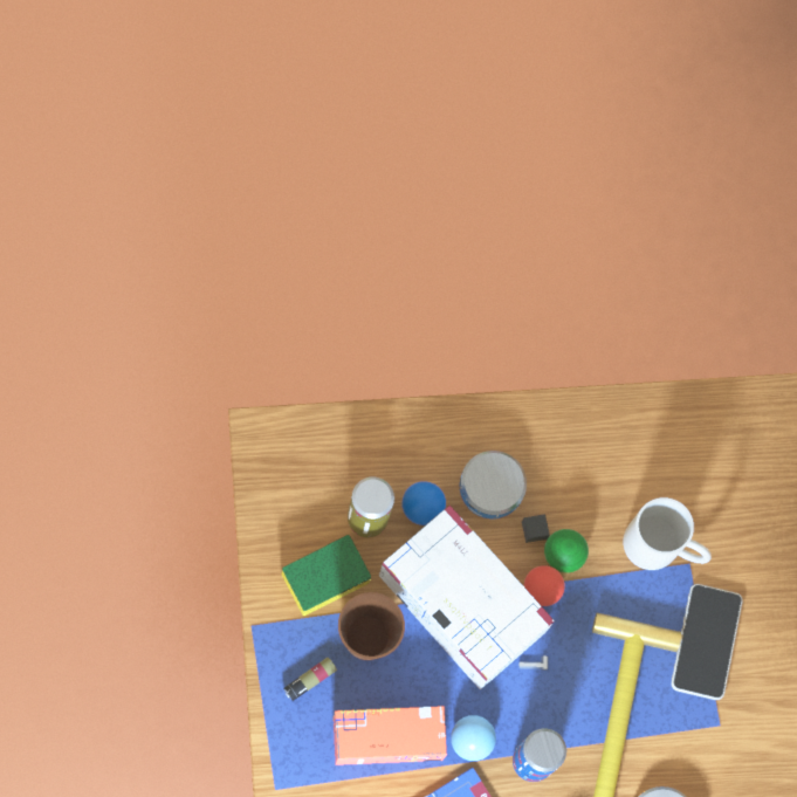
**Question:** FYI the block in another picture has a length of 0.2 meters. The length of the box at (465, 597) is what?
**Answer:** 0.2 meters

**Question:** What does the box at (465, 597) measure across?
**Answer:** 0.13 meters

